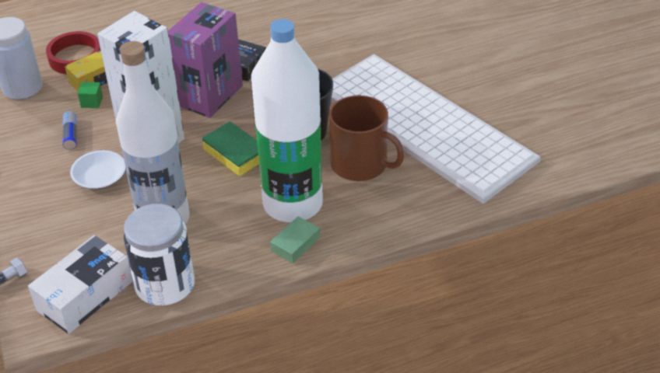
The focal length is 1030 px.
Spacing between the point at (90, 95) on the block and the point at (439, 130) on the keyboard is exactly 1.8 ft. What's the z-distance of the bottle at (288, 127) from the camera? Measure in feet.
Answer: 4.4
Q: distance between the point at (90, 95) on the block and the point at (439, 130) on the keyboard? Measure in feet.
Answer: 1.8
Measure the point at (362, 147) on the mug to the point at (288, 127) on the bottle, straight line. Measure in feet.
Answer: 0.6
